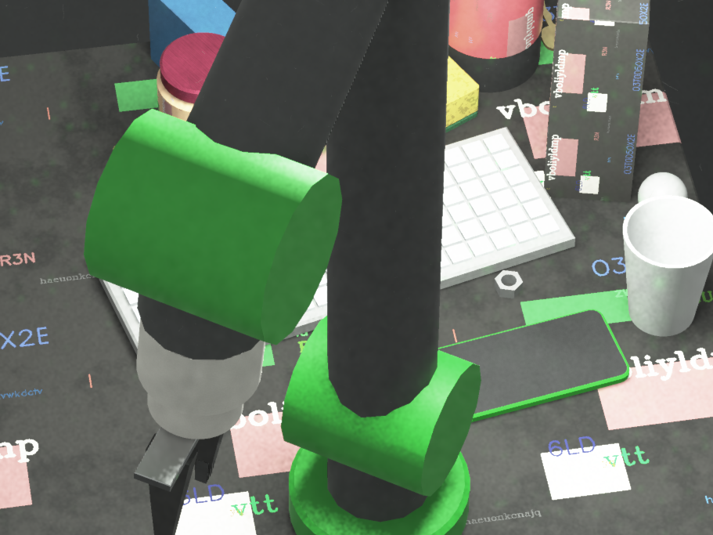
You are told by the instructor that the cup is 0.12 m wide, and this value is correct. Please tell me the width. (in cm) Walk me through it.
Real size = 12.0 cm (from the question)
Answer: 12.0 cm
